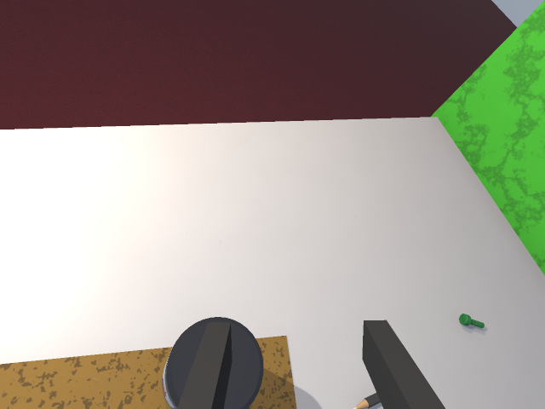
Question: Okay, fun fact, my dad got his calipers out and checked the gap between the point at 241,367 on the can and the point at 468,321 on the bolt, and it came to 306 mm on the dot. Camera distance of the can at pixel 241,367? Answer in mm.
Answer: 213 mm

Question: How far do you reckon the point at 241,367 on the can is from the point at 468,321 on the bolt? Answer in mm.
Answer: 306 mm

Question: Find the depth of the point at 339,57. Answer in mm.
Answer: 2024 mm

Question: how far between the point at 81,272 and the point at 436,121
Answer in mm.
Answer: 597 mm

